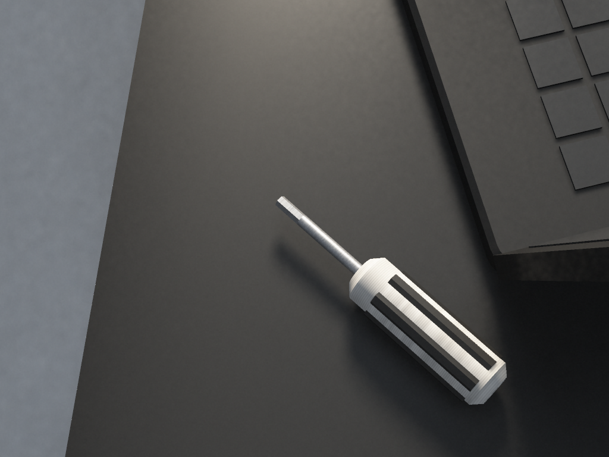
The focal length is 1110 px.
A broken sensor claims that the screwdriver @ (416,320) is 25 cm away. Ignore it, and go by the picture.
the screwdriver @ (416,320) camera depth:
34 cm
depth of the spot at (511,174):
36 cm
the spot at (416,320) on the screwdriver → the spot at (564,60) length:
11 cm
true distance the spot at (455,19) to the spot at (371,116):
4 cm
